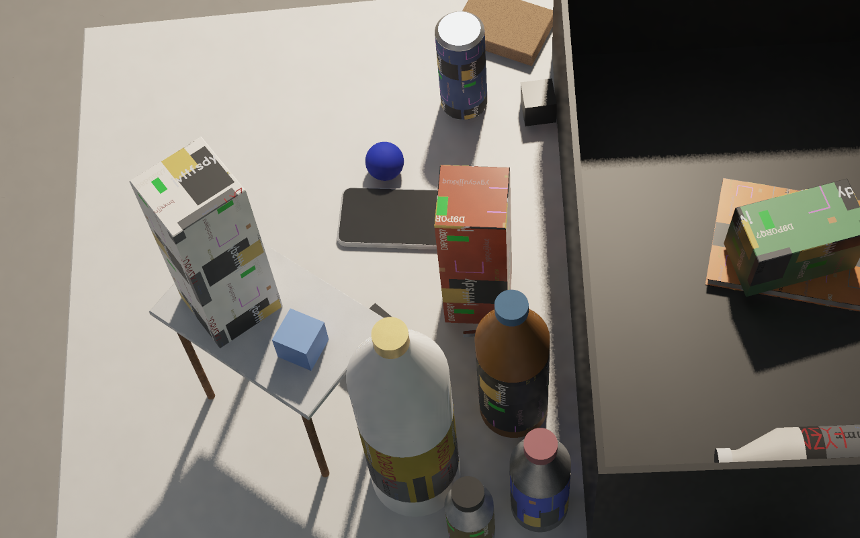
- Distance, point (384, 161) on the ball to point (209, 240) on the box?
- 0.433 meters
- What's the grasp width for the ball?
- 0.042 meters
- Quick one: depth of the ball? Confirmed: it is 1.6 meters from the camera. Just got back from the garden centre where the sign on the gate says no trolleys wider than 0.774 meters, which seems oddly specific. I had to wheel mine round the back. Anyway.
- 1.6 meters
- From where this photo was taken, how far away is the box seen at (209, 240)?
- 1.188 meters
